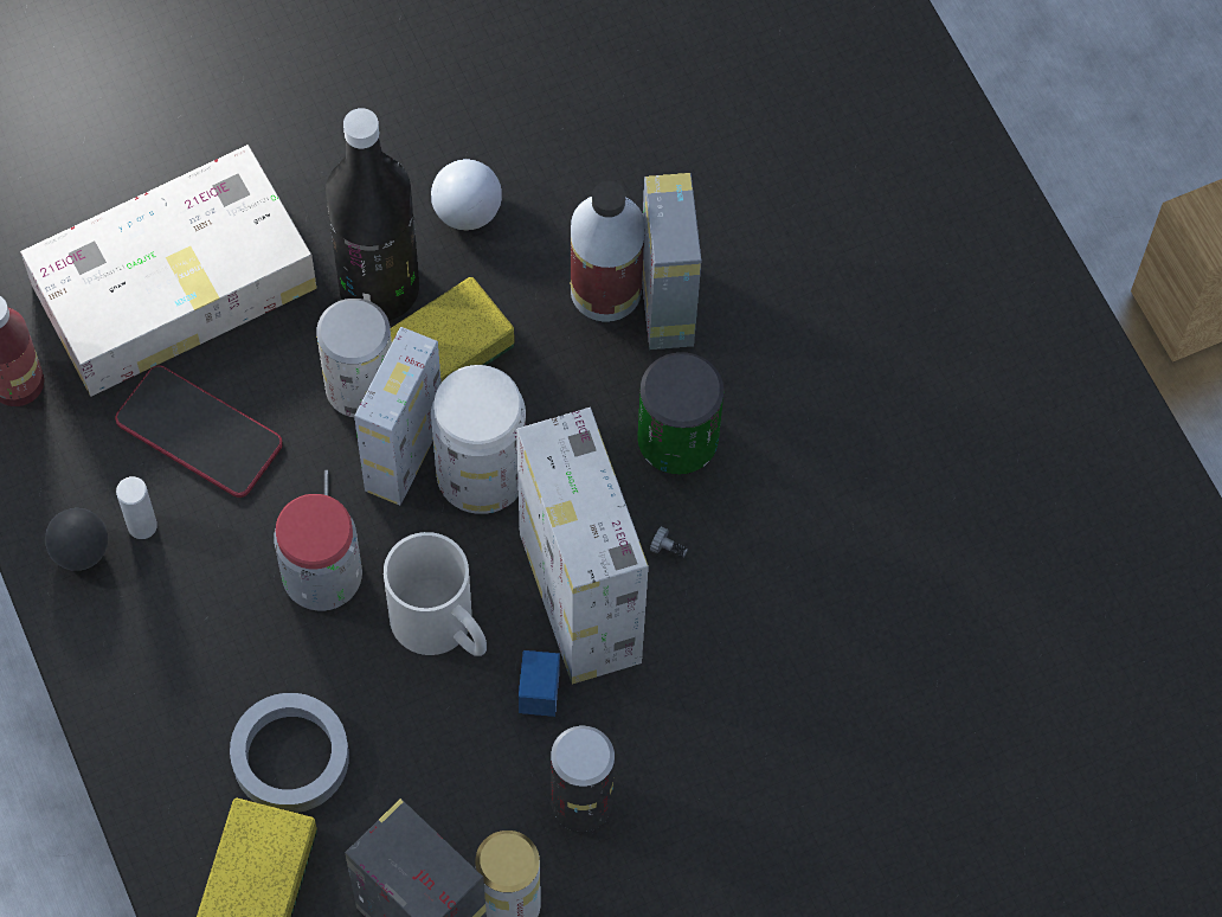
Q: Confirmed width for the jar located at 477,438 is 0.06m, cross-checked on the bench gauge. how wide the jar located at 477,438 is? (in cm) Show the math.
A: Actual size = 6.0 cm, as given
There's nothing to calculate: the width is 6.0 cm.
